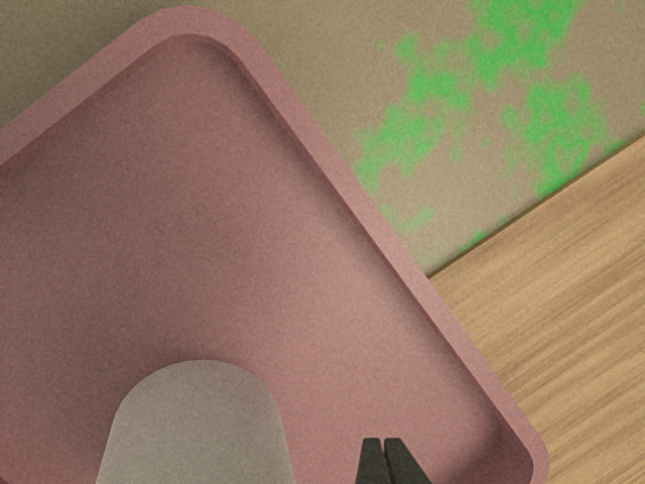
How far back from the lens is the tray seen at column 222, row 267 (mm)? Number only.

141

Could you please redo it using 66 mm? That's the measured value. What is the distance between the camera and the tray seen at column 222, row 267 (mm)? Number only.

66

